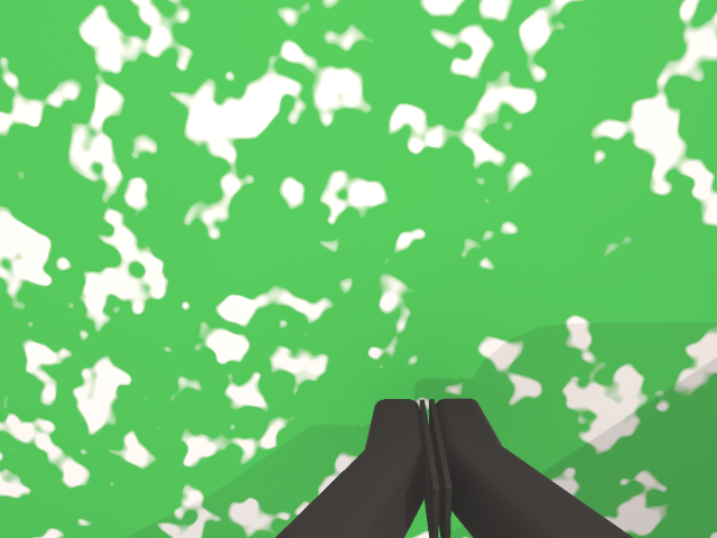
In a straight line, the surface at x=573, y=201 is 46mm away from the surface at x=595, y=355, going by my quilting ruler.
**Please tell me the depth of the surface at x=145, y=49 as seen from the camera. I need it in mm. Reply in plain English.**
The camera sees the surface at x=145, y=49 at a depth of 141mm.

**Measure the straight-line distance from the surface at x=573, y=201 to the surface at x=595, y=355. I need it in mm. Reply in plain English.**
The vector from the surface at x=573, y=201 to the surface at x=595, y=355 has a length of 46mm.

